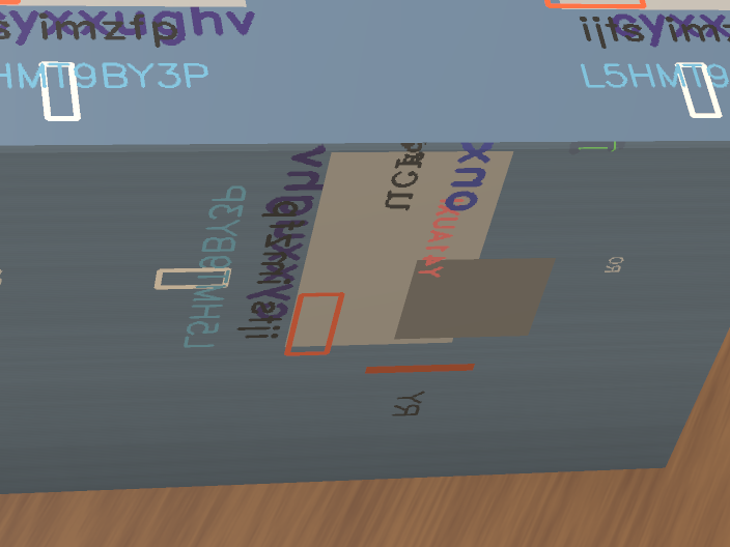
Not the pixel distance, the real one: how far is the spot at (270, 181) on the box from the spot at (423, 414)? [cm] 7.6 centimeters
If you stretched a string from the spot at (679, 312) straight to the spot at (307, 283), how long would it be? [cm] 6.9 centimeters
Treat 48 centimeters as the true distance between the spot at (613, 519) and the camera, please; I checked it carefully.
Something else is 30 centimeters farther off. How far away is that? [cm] 78 centimeters
